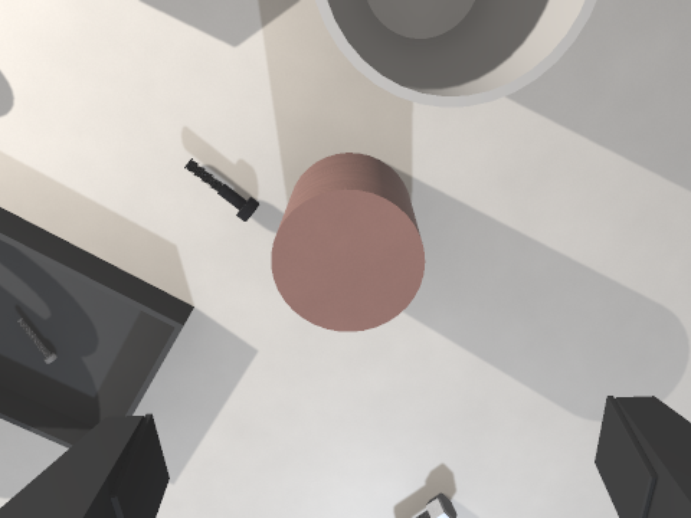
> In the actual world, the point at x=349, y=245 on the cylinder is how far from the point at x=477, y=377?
Around 13.6 cm.
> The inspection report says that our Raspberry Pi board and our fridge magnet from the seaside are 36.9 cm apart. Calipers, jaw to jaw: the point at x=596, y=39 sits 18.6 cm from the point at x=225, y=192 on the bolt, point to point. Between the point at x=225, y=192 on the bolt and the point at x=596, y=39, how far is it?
18.6 cm.
